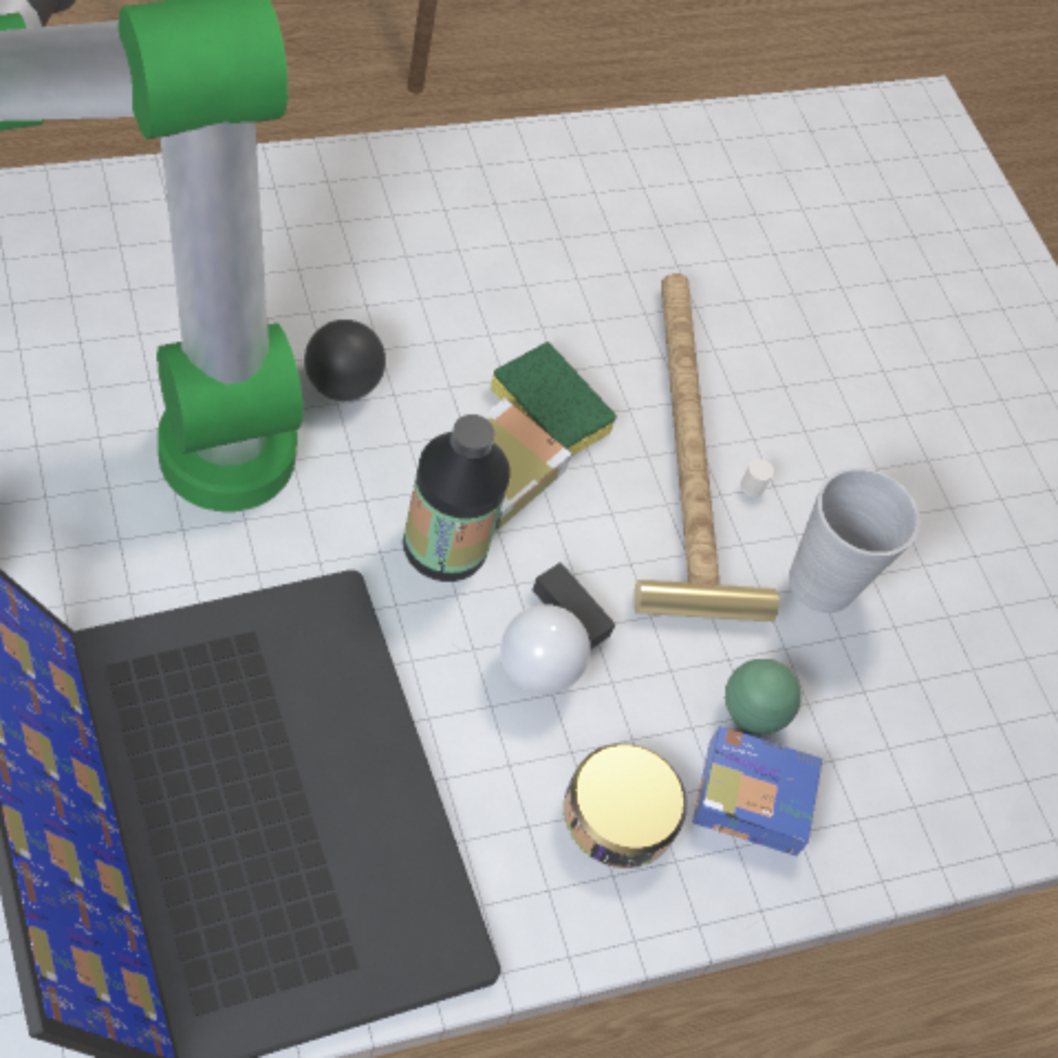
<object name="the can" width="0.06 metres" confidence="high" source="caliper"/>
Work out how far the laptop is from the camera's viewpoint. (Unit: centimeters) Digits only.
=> 81.1
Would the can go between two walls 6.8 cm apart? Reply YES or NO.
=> YES
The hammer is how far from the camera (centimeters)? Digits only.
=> 94.8
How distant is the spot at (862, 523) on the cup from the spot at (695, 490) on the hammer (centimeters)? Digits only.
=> 9.7
